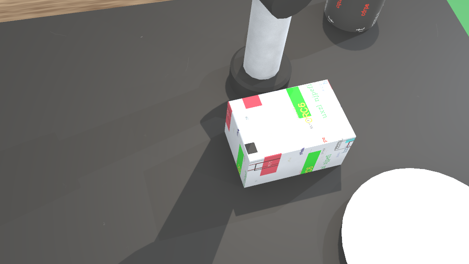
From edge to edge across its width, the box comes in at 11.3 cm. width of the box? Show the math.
Physical size ≈ 11.3 cm (given)
Answer: 11.3 cm
